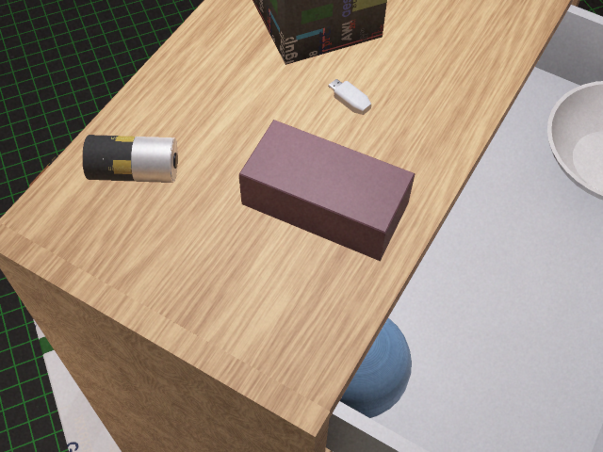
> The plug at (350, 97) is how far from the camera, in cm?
49 cm.
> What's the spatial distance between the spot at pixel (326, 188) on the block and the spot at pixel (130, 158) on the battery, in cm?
11.2 cm.
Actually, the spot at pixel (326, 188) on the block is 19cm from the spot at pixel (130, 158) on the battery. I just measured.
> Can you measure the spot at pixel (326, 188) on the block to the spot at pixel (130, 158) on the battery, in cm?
19 cm.
